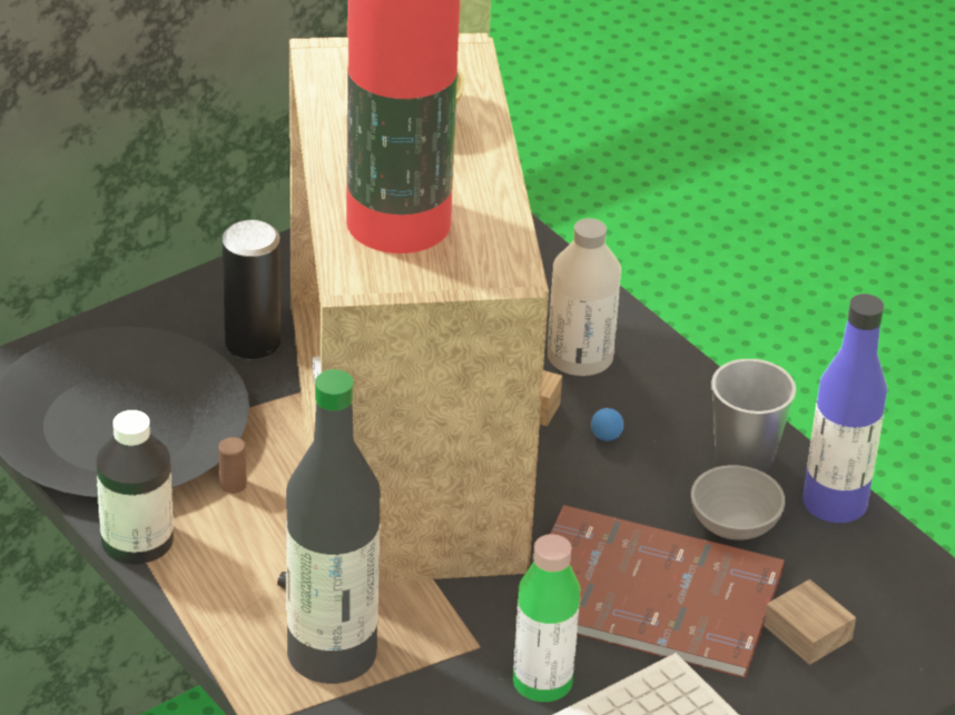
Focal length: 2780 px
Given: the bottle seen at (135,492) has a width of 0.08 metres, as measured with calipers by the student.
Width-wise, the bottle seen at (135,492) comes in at 0.08 metres.
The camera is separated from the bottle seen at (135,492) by 3.1 metres.
